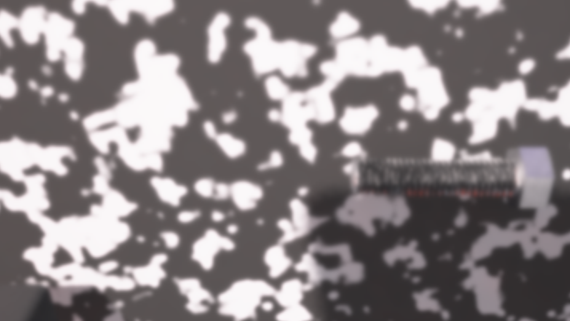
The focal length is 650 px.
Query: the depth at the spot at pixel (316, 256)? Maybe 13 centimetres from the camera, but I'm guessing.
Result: 9.7 centimetres
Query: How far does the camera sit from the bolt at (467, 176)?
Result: 8.4 centimetres
